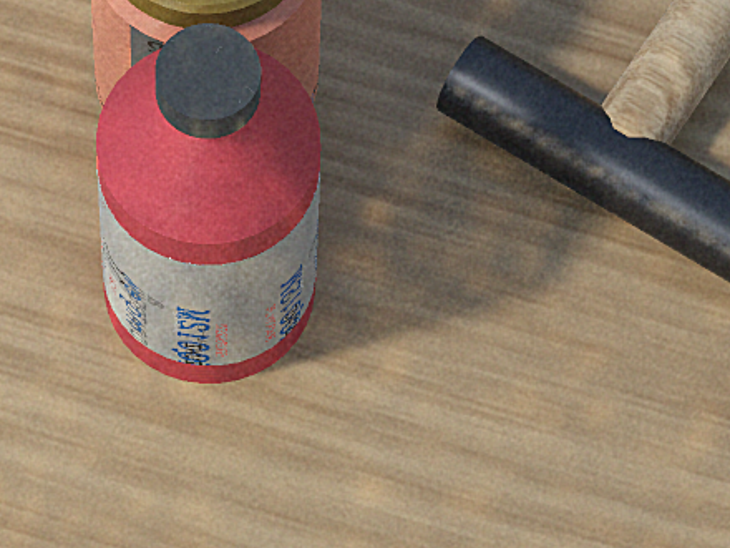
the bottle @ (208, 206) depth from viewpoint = 1.56 metres
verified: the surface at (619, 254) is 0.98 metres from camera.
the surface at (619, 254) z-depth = 0.98 metres
